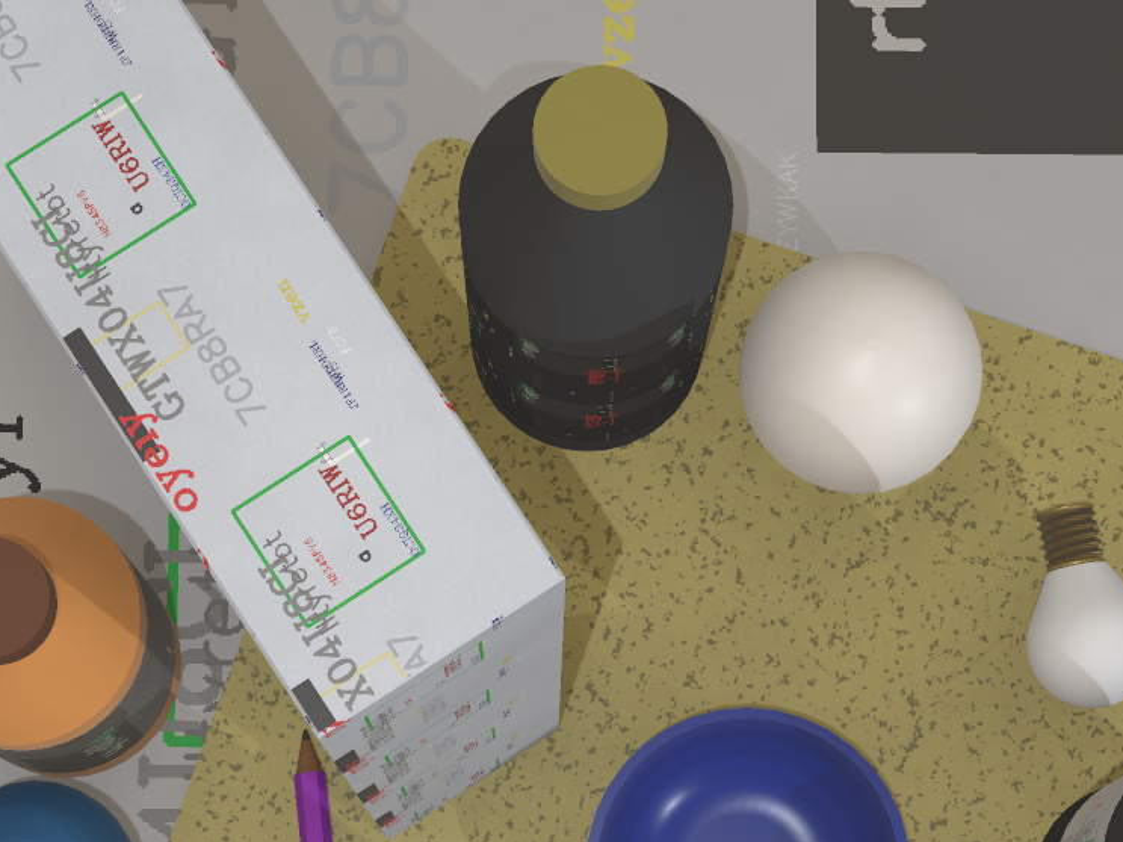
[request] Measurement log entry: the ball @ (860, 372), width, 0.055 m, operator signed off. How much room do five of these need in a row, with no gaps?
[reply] 0.275 m
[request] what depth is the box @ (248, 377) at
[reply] 0.535 m
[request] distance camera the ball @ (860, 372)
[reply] 0.728 m
